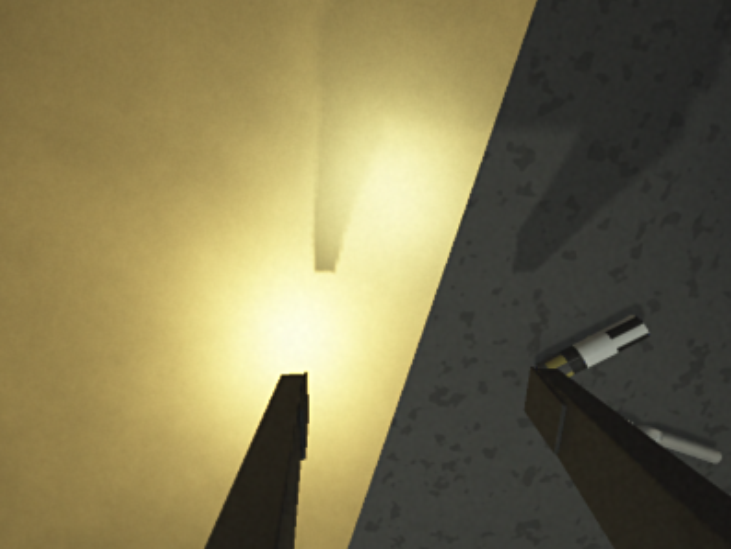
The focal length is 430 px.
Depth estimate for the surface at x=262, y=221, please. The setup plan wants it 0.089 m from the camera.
0.165 m
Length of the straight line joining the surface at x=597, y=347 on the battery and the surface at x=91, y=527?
0.244 m
